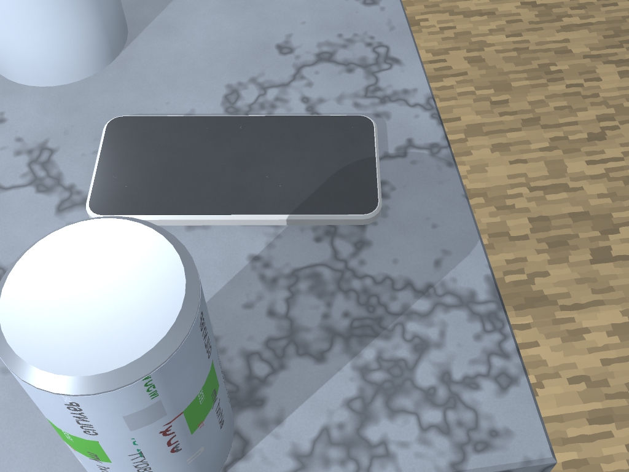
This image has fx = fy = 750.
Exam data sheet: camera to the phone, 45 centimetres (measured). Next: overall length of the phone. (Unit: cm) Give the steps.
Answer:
Depth: about 45.0 cm (given)
Edges: (93, 170), (379, 169)
Span in pixels = sqrt((379 - 93)^2 + (170 - 169)^2) = 286 px
Real span = depth * span in pixels / focal length = 45.0 * 286 / 750 = 17.2 cm
